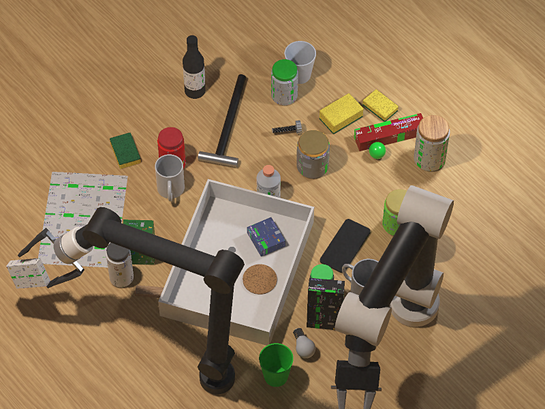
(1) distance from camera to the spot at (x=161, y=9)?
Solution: 5.09 m
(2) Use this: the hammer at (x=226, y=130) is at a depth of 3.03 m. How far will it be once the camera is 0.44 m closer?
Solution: 2.59 m
